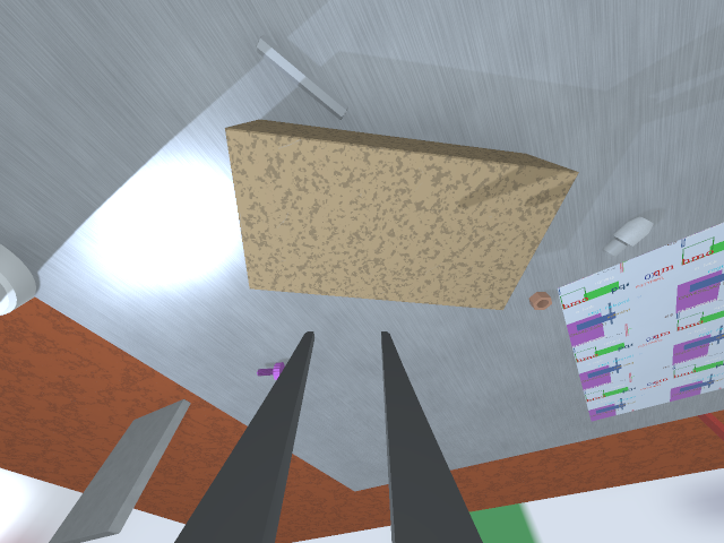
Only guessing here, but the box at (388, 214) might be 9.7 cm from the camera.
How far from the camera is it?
15.2 cm.
